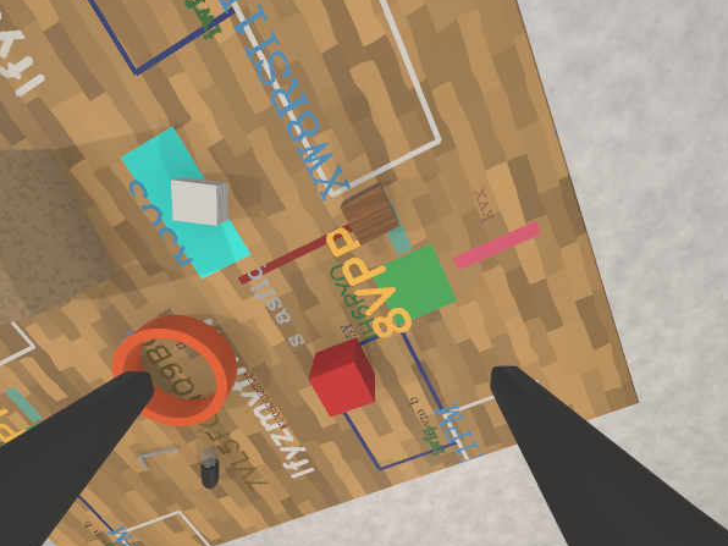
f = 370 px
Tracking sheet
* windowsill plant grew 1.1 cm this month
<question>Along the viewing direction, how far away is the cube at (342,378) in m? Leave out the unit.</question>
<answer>0.275</answer>
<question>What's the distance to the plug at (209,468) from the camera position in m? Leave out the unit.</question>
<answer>0.341</answer>
